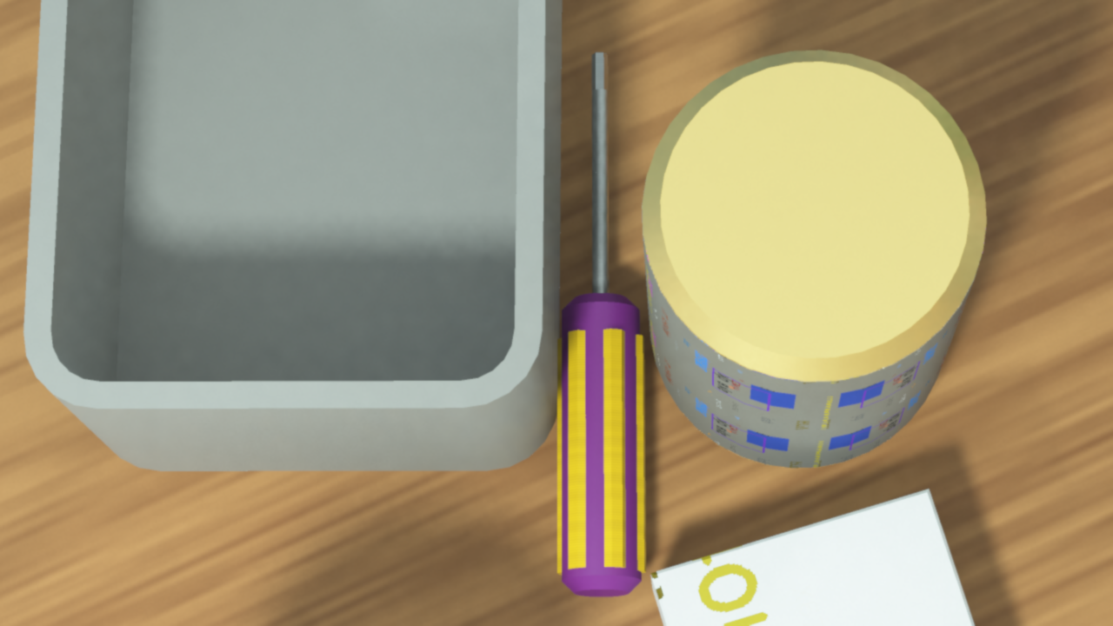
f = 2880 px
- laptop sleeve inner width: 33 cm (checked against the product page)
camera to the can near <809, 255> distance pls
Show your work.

Actual size ≈ 7.2 cm
Edges: (645, 268), (983, 248)
Size in pixels = √((983 − 645)² + (268 − 248)²) = 339 px
Distance = focal length × actual size ÷ size in pixels = 2880 × 7.2 ÷ 339 = 61.2 cm
